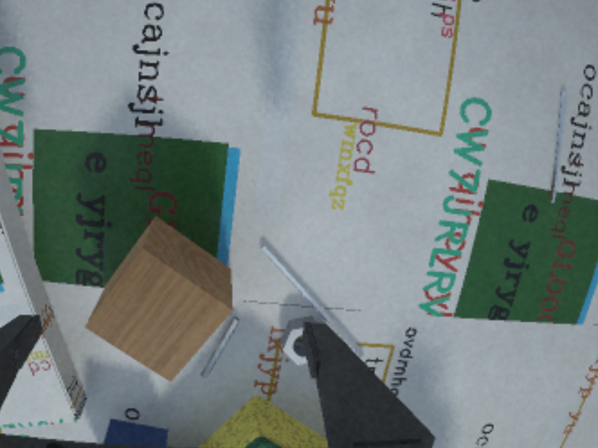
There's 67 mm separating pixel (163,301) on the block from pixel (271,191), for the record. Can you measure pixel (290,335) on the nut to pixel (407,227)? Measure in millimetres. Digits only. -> 72
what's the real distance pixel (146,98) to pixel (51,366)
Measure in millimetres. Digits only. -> 127
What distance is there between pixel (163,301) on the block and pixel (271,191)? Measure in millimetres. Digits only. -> 67
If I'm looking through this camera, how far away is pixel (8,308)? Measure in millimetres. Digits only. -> 199
